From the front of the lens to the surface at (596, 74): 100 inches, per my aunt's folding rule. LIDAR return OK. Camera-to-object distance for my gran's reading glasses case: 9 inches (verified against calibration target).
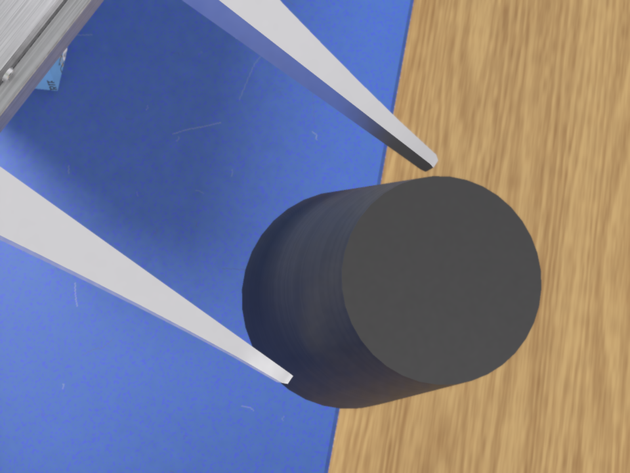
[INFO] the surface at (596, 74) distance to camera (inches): 100
